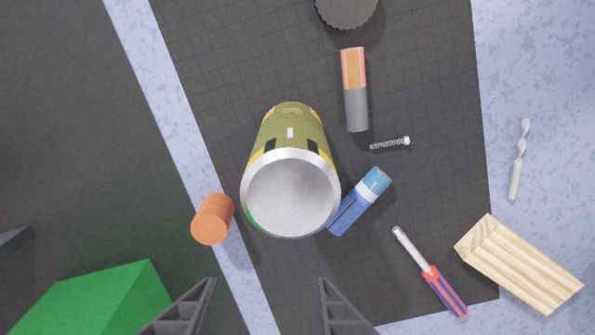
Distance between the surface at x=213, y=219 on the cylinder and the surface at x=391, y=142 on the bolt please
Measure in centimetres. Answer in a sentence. I get 16.4 centimetres.
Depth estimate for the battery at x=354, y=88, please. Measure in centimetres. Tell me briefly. 27.6 centimetres from the camera.
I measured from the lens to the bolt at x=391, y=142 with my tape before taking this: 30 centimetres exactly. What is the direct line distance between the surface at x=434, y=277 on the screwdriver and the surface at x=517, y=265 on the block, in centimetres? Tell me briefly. Straight line: 7.4 centimetres.
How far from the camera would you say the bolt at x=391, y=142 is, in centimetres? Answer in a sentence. It's 30 centimetres, as stated.
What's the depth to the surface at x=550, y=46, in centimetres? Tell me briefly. Depth: 27.9 centimetres.
